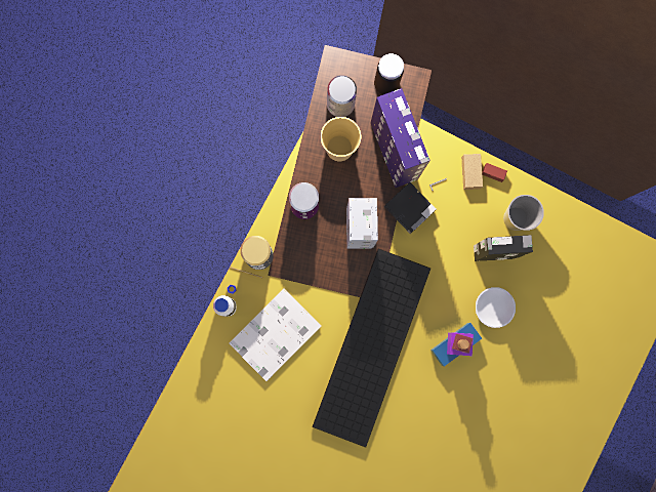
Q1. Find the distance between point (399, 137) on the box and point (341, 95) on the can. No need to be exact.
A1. 19 centimetres

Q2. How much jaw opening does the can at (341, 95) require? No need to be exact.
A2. 6 centimetres

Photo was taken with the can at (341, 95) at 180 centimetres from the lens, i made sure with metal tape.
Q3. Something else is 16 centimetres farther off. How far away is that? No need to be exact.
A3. 196 centimetres

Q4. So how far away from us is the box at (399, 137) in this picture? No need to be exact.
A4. 170 centimetres

